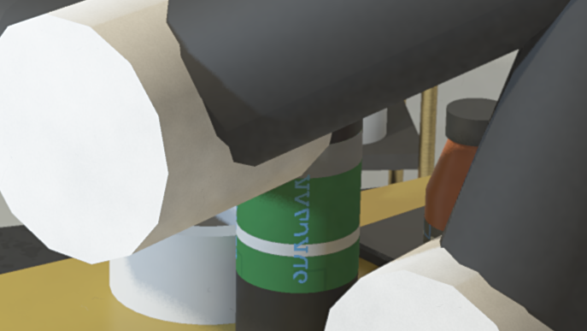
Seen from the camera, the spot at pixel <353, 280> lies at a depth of 114.8 cm.
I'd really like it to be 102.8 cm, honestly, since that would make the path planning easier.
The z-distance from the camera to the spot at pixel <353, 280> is 114.8 cm.
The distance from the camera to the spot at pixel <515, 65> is 89.2 cm.
